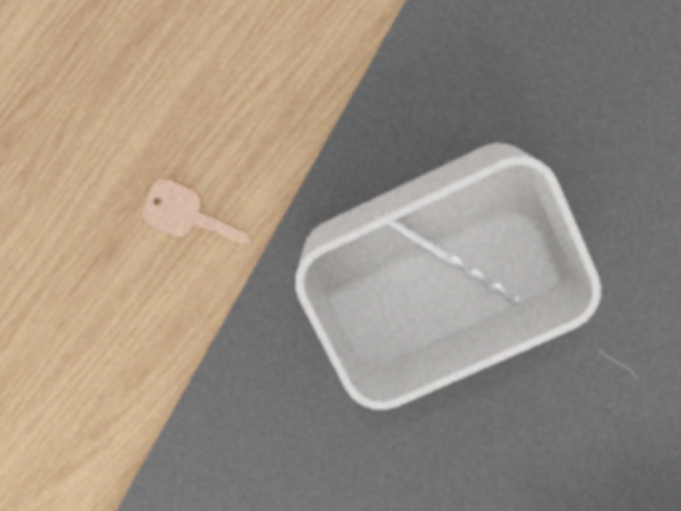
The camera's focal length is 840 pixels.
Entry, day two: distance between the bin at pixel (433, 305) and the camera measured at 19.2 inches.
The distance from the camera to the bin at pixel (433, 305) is 19.2 inches.
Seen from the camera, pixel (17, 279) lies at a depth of 19.6 inches.
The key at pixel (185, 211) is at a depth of 18.9 inches.
